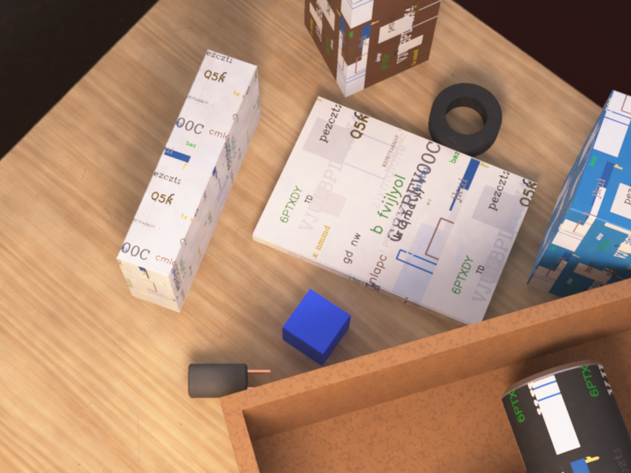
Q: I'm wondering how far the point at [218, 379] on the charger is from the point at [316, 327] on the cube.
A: 7.9 centimetres
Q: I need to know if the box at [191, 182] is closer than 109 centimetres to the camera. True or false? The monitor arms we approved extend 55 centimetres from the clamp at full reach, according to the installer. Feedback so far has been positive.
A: True
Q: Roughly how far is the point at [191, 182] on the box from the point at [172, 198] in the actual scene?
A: 1.8 centimetres
